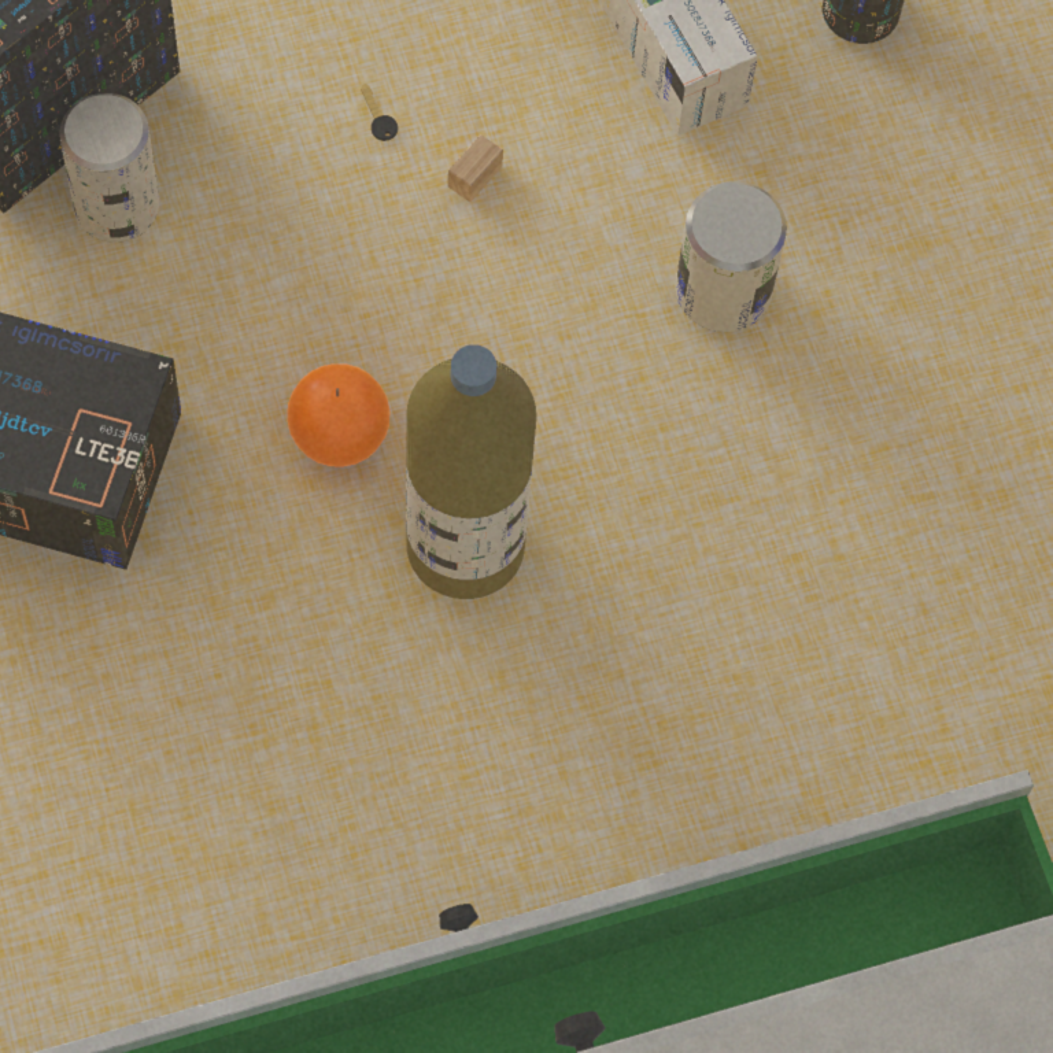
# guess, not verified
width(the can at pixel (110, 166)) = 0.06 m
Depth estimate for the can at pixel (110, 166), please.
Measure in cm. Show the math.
True size ~ 6.4 cm
Edge pixels: (67, 176), (152, 159)
Size in pixels = sqrt((152 - 67)**2 + (176 - 159)**2) = 87 px
Focal length ~ 3310 px
Distance from the camera = focal length * true size / size in pixels = 3310 * 6.4 / 87 = 243.5 cm
